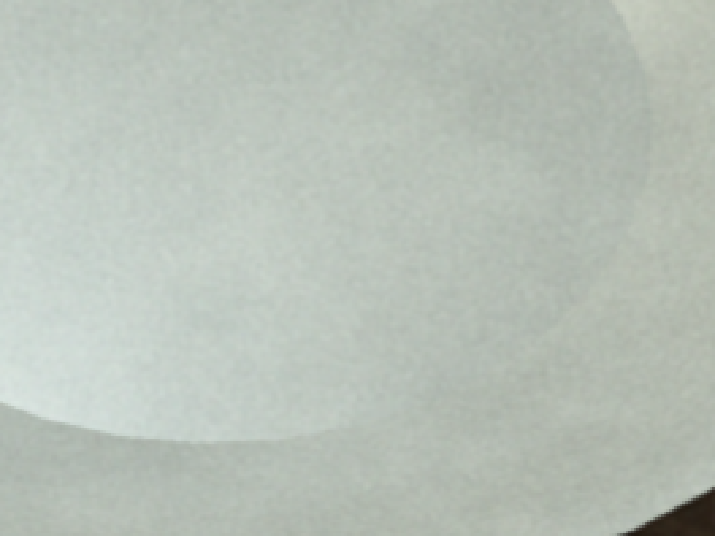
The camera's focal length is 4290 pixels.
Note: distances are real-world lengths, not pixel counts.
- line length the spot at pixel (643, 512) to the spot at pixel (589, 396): 2.7 cm
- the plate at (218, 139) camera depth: 45 cm
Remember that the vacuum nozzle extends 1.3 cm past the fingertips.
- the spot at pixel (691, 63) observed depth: 45.6 cm
